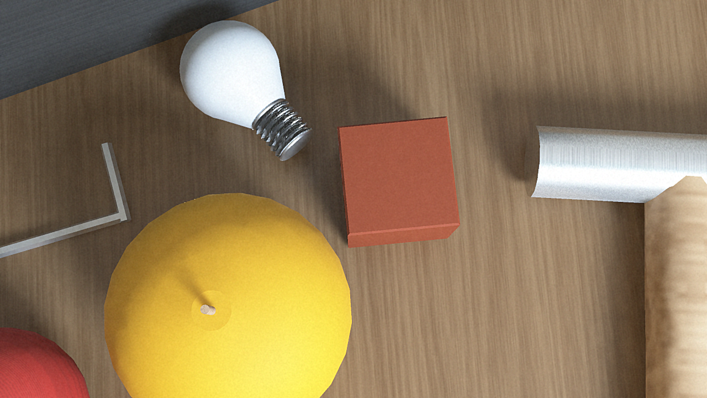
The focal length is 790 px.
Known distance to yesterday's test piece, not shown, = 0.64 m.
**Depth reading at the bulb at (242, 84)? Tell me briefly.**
The depth is 0.281 m.

